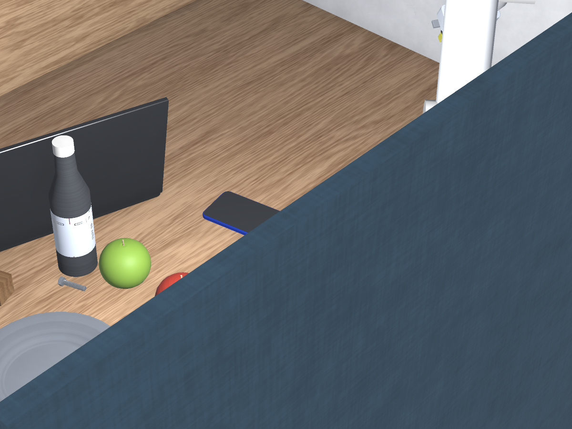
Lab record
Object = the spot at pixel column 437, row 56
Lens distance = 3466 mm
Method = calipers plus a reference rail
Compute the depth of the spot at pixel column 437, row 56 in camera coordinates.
3466 mm.
